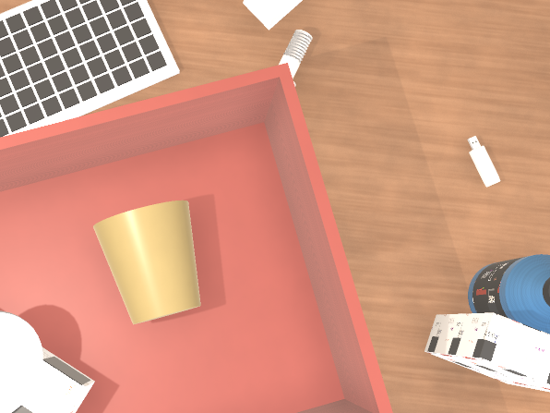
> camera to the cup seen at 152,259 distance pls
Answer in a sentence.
Along the camera's viewing axis, the cup seen at 152,259 is 776 mm out.
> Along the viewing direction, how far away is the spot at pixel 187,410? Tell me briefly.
The depth of the spot at pixel 187,410 is 845 mm.
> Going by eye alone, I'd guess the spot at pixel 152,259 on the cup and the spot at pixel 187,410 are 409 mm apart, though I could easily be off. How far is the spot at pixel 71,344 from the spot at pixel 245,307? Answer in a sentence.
The 3D distance between the spot at pixel 71,344 and the spot at pixel 245,307 comes to 171 mm.
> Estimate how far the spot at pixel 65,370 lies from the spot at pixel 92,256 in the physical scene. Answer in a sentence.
Taking depth into account, the spot at pixel 92,256 and the spot at pixel 65,370 are 119 mm apart.
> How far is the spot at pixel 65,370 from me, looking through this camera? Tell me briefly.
The spot at pixel 65,370 sits 787 mm from the camera.
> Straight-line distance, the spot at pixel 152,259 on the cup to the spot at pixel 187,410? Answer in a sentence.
Measured in 3D, the distance from the spot at pixel 152,259 on the cup to the spot at pixel 187,410 is 164 mm.
